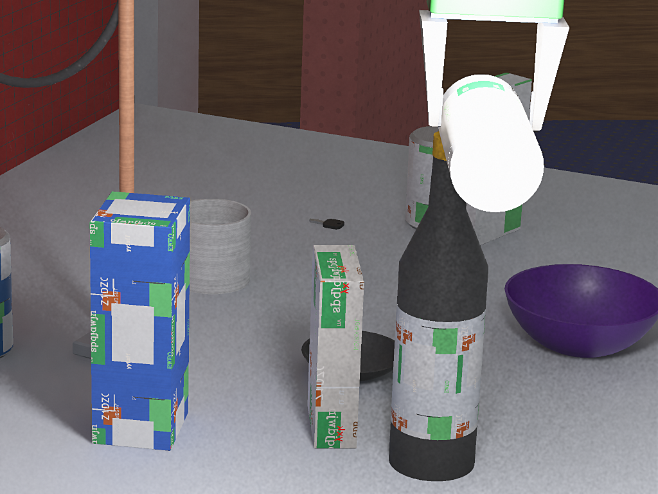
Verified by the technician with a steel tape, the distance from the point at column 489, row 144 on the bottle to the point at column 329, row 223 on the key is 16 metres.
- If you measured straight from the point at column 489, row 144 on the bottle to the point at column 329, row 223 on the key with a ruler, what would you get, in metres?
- 16 metres can't be right. It looks like about 0.94 metres.
